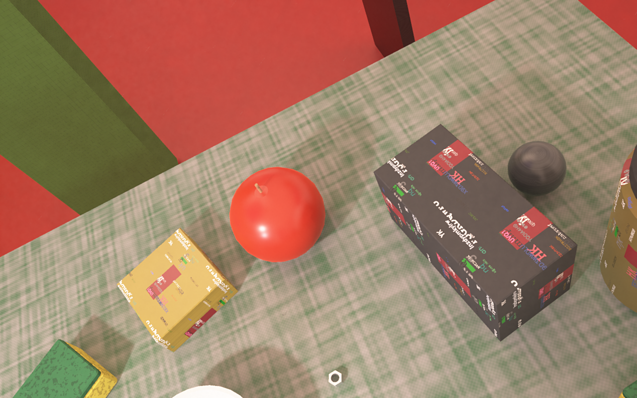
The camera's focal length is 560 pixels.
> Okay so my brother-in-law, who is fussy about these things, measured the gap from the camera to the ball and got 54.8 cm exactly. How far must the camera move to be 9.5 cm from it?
45.3 cm.
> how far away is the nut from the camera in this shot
55.2 cm.
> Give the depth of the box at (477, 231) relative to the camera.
48.3 cm.
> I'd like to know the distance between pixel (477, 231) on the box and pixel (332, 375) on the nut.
20.4 cm.
